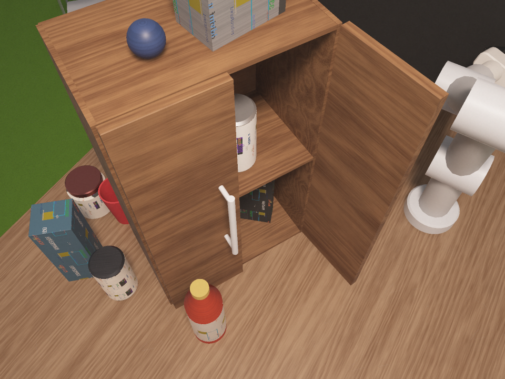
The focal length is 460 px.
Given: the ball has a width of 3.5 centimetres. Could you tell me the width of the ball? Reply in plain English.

For the ball, the width is 3.5 centimetres.

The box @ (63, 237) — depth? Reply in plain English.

The depth of the box @ (63, 237) is 66.5 centimetres.

